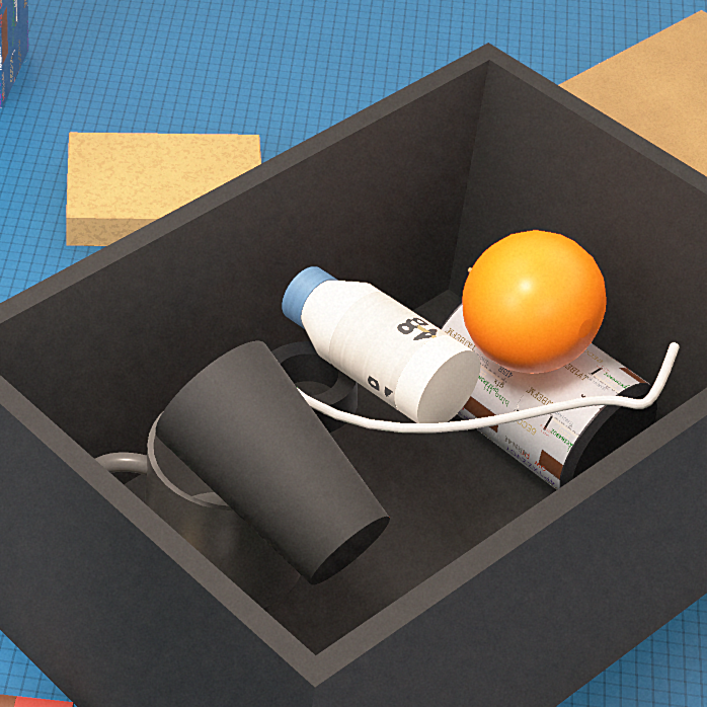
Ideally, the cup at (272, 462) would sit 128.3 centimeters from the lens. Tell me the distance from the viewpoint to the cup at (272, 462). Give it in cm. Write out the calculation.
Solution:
Physical size ≈ 11.5 cm
Edge pixels: (196, 375), (368, 547)
Size in pixels = √((368 − 196)² + (547 − 375)²) = 243 px
Focal length ≈ 2060 px
Distance = focal length × physical size / size in pixels = 2060 × 11.5 / 243 = 97.5 cm
